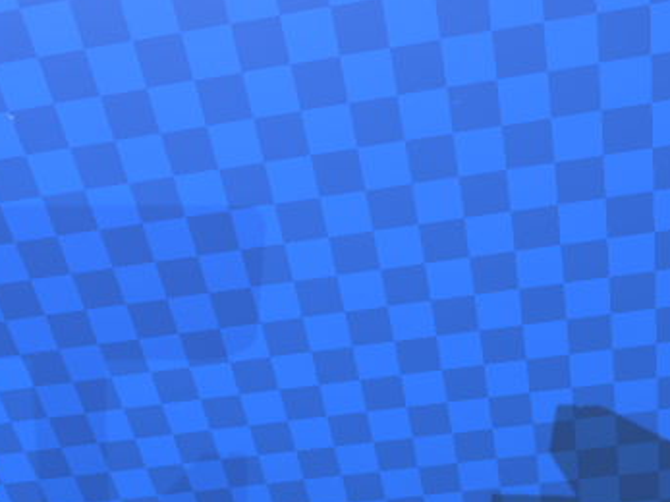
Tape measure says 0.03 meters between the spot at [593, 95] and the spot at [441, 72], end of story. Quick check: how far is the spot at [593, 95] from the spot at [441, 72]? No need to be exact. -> It's 0.03 meters, as stated.
